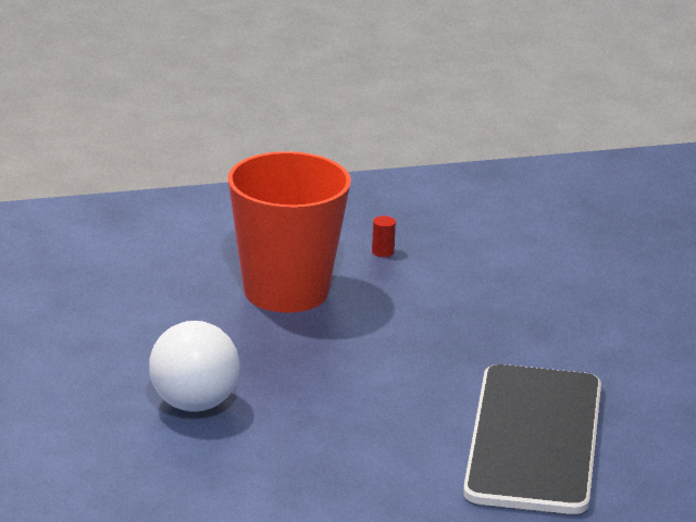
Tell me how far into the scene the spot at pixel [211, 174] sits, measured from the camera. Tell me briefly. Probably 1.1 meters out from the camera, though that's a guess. The camera is separated from the spot at pixel [211, 174] by 3.69 meters.
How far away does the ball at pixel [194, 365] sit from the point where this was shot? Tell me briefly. The ball at pixel [194, 365] is at a depth of 1.57 meters.
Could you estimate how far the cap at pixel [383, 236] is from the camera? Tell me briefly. The depth of the cap at pixel [383, 236] is 1.78 meters.
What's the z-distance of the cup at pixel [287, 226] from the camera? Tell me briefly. The distance from the camera to the cup at pixel [287, 226] is 1.68 meters.
